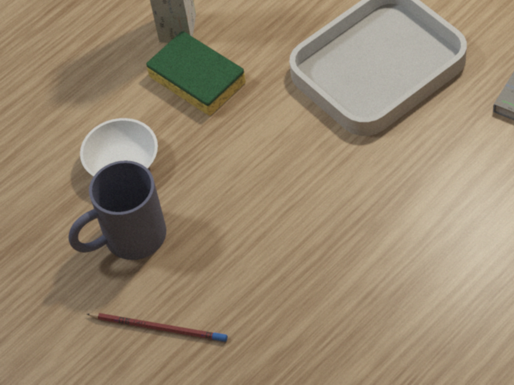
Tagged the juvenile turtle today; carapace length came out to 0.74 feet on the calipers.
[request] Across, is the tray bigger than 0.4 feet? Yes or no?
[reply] yes
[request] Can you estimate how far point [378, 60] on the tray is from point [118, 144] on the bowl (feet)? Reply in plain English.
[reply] Measured point to point, point [118, 144] on the bowl and point [378, 60] on the tray are 1 foot apart.
